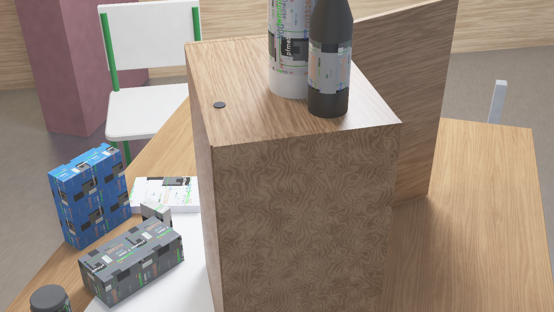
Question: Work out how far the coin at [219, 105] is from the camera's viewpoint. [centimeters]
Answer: about 90.7cm

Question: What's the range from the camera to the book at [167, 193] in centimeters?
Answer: about 159.4cm

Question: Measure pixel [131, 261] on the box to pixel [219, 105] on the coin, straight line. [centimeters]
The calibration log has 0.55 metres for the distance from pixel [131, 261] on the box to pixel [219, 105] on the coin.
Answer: 55cm

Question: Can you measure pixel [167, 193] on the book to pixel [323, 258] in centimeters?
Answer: about 72.5cm

